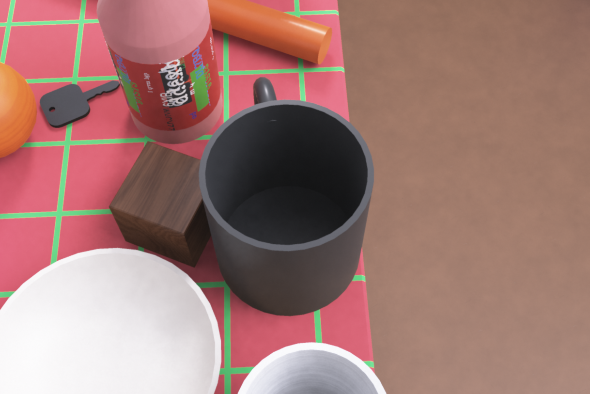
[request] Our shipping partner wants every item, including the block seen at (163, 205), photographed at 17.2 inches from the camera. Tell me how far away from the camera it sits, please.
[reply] 15.2 inches.
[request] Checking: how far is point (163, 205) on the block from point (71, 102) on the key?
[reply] 5 inches.
